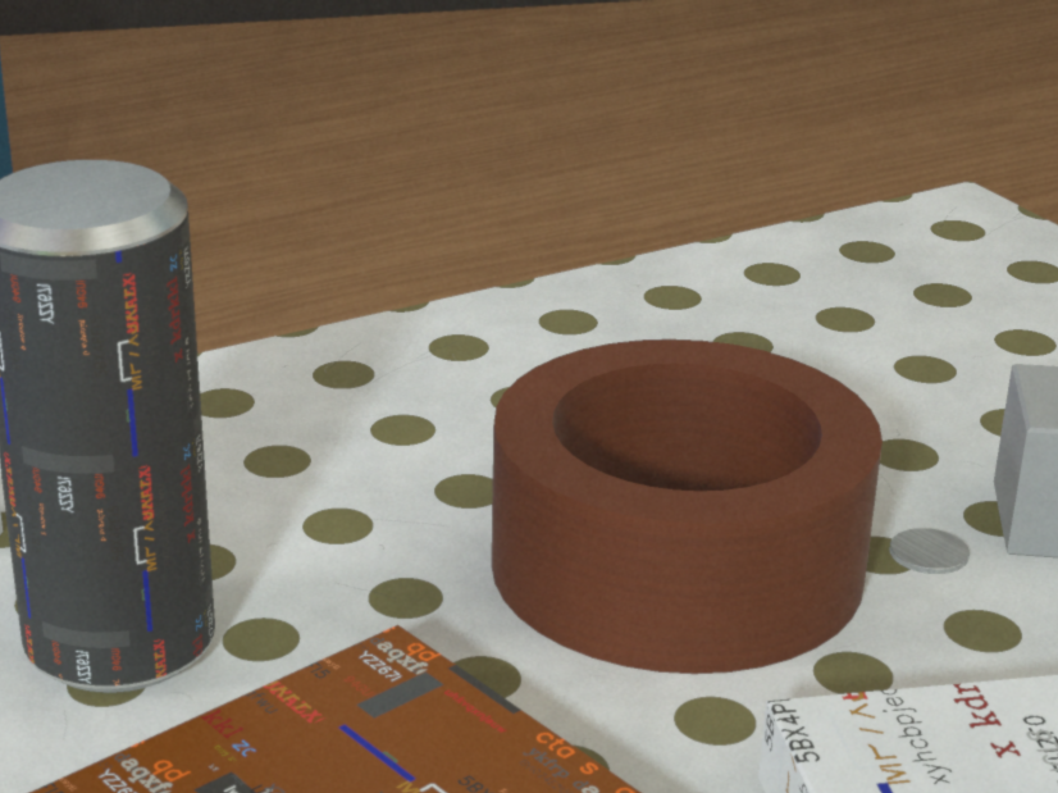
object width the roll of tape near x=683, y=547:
10 cm
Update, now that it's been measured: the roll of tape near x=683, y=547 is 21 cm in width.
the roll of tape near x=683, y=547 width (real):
21 cm
